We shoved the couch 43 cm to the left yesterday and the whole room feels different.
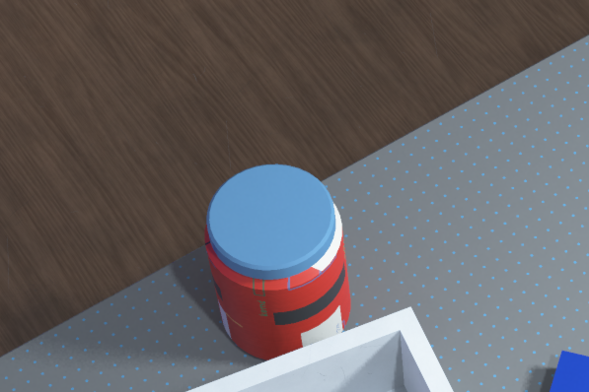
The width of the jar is 9 cm.
